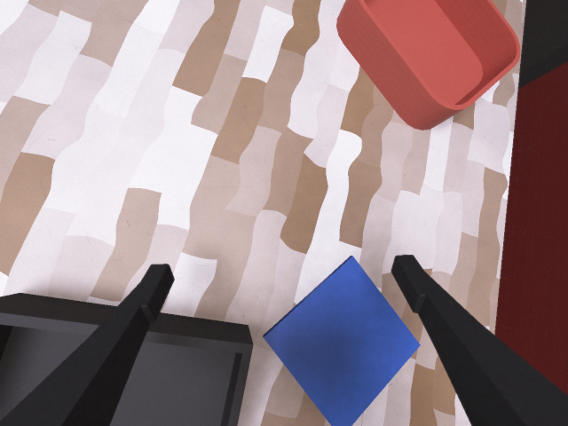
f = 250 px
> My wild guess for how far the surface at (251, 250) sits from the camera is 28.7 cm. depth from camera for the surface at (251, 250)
15.4 cm.
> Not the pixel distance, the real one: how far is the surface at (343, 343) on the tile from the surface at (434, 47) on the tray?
24.7 cm.
